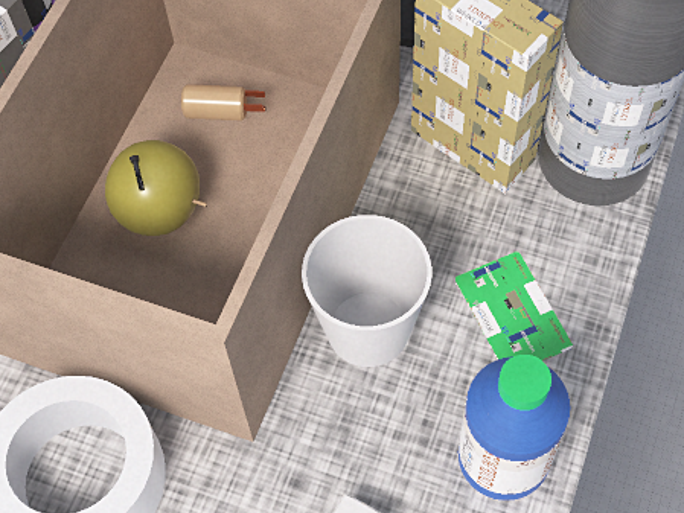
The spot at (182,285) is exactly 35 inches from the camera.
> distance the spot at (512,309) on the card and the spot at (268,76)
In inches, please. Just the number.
11
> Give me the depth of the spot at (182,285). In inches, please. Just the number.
35
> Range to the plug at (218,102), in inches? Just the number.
37
